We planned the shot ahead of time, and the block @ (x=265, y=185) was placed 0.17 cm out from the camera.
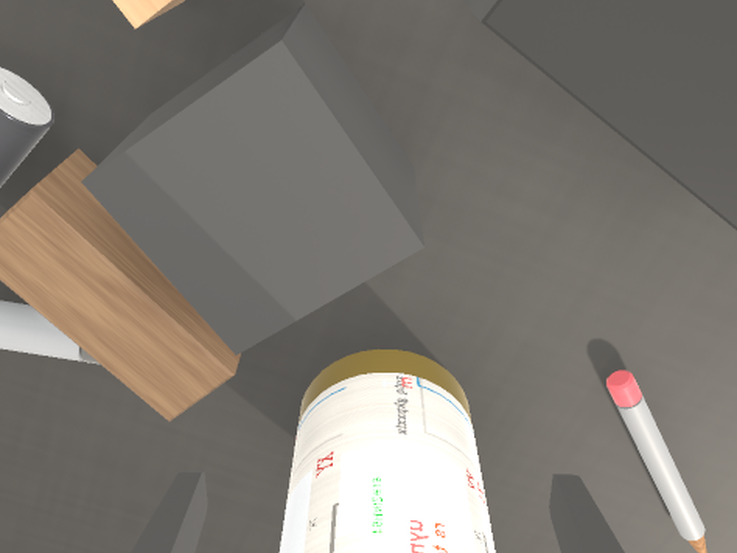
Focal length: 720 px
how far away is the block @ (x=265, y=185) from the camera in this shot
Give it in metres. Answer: That 0.17 cm doesn't fit this picture. I'd estimate 0.175 m.
